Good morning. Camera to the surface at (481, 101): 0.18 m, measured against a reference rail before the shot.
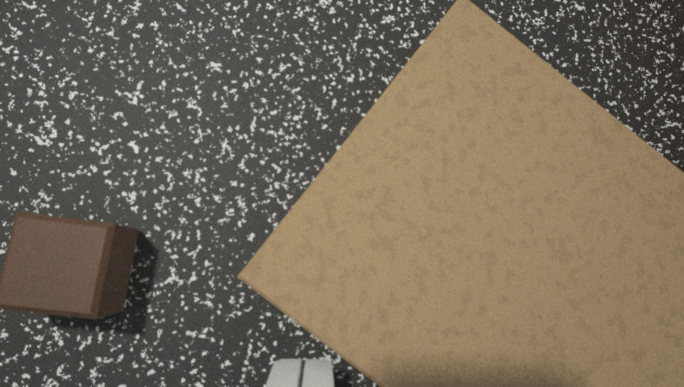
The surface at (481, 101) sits 0.18 m from the camera.
